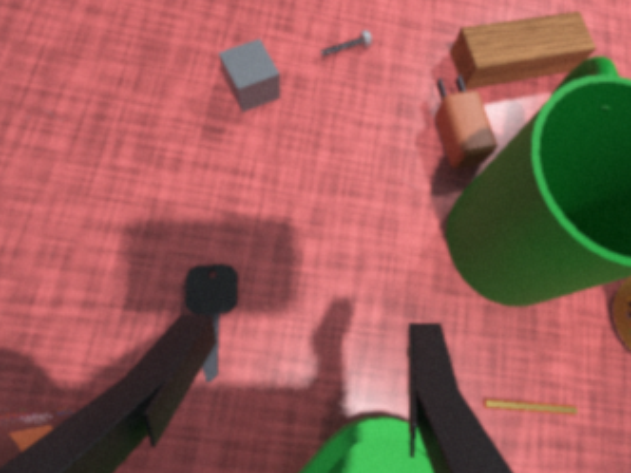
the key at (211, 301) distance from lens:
25 cm
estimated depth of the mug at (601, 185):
23 cm
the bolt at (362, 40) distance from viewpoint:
29 cm
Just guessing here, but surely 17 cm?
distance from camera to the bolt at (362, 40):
29 cm
